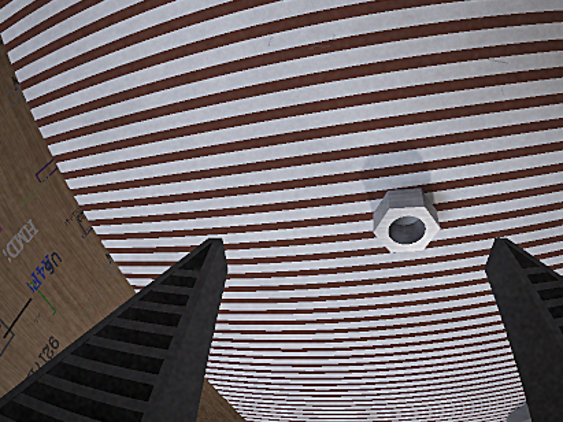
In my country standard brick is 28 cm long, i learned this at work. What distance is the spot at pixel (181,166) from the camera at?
17.8 cm

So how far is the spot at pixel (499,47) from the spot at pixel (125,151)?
17.5 cm

